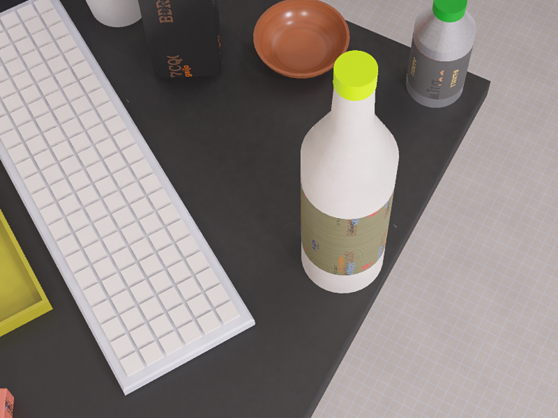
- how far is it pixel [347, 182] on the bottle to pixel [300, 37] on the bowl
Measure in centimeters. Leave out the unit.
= 34.1
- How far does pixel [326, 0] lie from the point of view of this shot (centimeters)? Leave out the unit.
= 190.8
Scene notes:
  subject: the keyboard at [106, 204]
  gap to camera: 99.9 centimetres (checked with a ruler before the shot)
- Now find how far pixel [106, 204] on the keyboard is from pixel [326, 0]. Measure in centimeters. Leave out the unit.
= 101.2
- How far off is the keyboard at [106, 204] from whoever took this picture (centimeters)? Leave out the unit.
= 99.9
